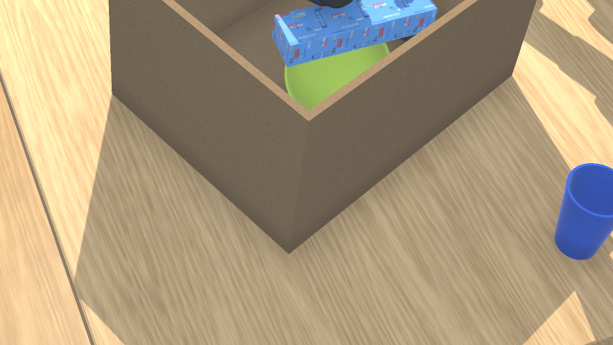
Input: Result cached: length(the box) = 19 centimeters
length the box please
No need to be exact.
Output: 19 centimeters
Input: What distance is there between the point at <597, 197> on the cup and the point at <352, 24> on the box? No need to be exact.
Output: Approx. 33 centimeters
